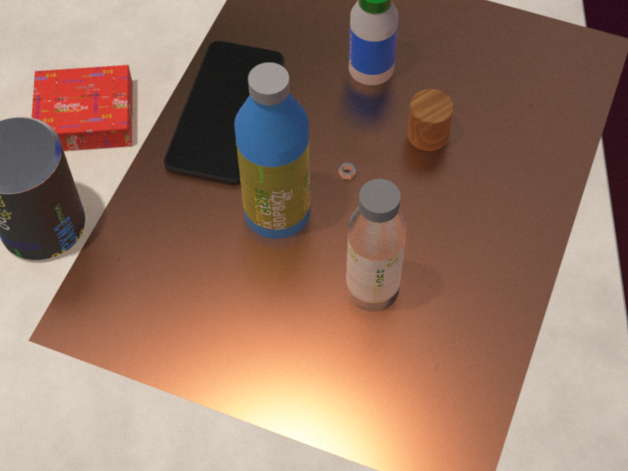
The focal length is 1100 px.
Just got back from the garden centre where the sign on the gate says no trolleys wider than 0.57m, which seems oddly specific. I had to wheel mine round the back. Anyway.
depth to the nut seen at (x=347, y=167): 0.98m.
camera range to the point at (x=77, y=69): 1.01m.
